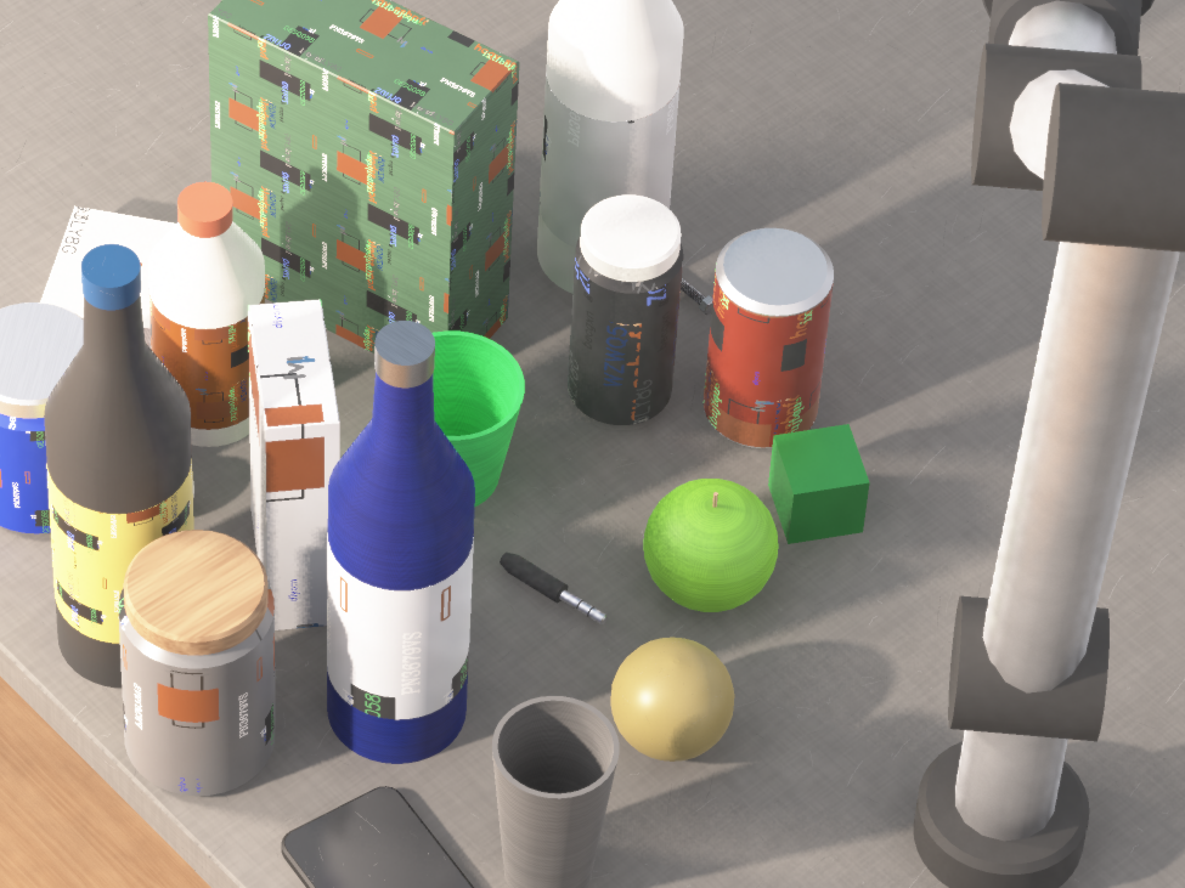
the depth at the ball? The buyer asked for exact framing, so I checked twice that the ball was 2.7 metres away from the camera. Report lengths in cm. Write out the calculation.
Depth ≈ 270.0 cm (given)
There's nothing to calculate: the depth is 270.0 cm.
